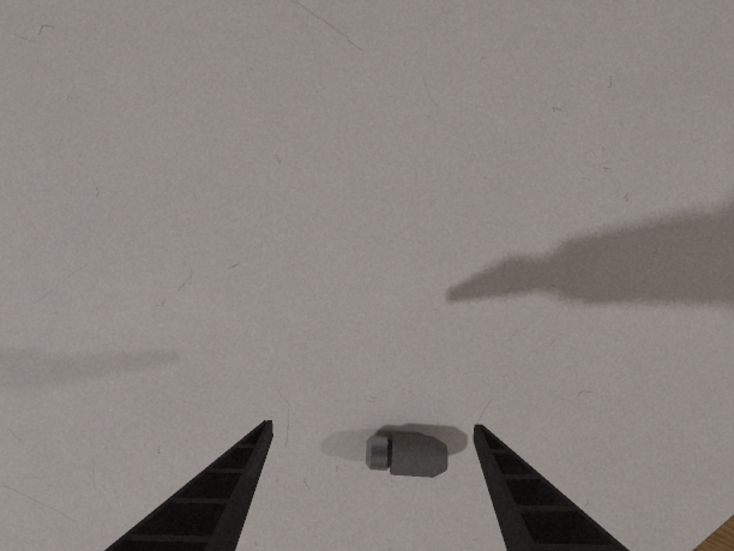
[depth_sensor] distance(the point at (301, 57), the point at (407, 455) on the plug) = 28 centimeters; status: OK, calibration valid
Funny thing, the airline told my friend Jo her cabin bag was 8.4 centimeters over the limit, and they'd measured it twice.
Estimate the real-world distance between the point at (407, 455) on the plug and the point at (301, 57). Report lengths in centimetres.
28 centimeters.
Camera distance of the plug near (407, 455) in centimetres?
29.7 centimeters.
